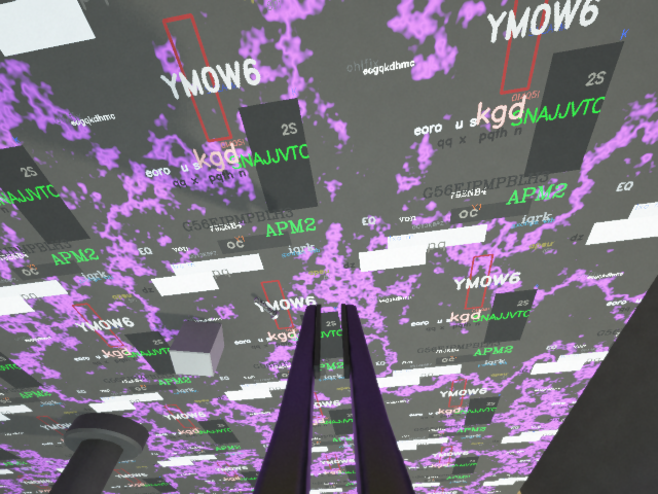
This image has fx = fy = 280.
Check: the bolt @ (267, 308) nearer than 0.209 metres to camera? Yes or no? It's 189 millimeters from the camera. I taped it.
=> yes
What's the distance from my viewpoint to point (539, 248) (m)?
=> 0.168 metres
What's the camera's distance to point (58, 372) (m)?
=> 0.235 metres
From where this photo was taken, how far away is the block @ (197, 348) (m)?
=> 0.183 metres
